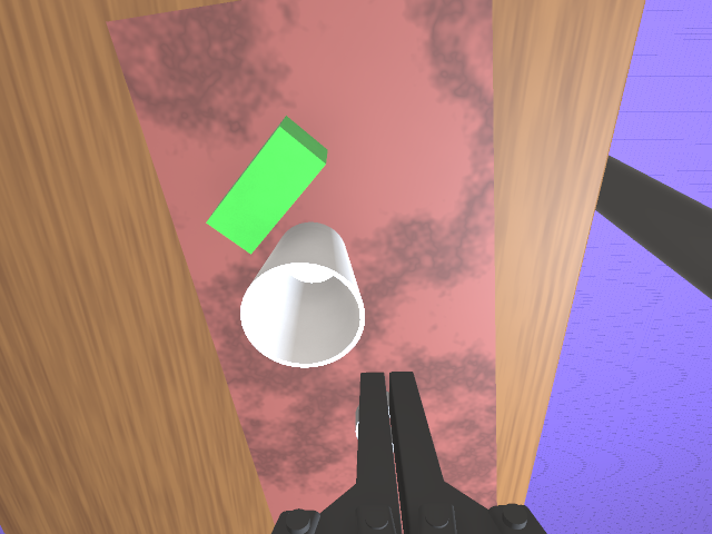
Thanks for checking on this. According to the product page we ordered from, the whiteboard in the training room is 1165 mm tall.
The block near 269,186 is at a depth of 312 mm.
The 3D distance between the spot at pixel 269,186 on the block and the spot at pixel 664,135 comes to 1227 mm.
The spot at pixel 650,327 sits 1452 mm from the camera.
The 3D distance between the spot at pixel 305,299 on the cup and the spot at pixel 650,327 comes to 1431 mm.
